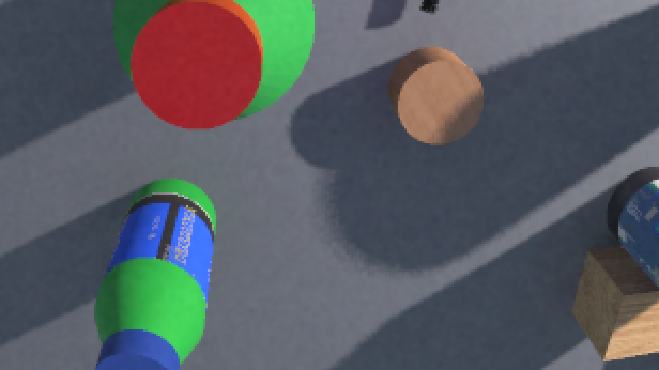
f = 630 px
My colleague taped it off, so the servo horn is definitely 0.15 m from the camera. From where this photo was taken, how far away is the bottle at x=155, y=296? 0.224 m
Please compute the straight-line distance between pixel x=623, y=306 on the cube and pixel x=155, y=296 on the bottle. 0.238 m
